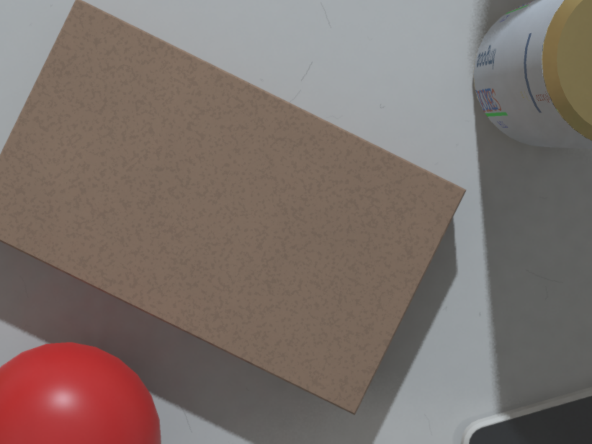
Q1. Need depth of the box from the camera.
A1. 547mm

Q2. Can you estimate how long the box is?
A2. 187mm

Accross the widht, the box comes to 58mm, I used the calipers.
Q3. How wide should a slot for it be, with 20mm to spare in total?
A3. 78mm

